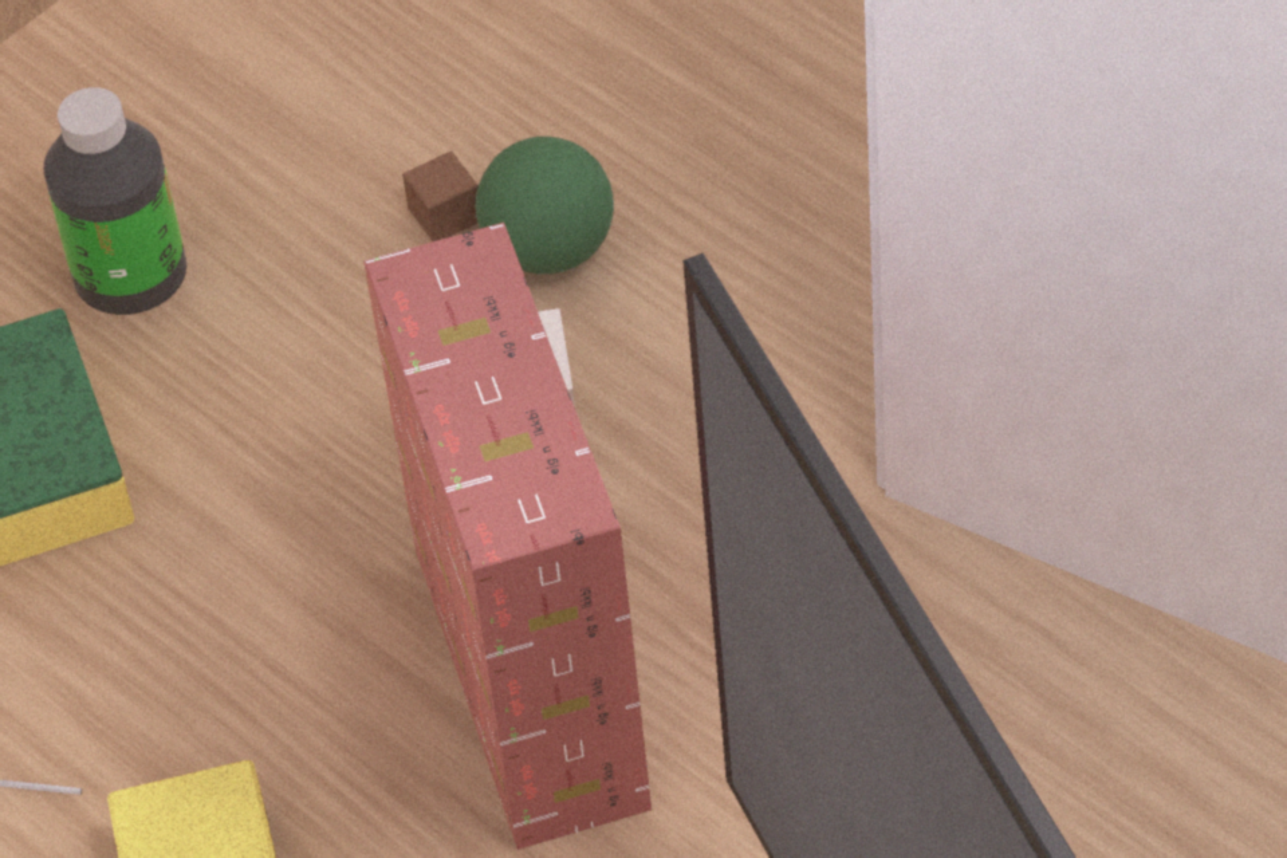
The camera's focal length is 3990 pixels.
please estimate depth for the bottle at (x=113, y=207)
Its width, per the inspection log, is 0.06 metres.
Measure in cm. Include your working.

Actual span = 6.0 cm (given)
Endpoints: (55, 215), (169, 186)
Span in pixels = sqrt((169 - 55)**2 + (215 - 186)**2) = 118 px
Distance from the camera = focal length * actual span / span in pixels = 3990 * 6.0 / 118 = 202.9 cm
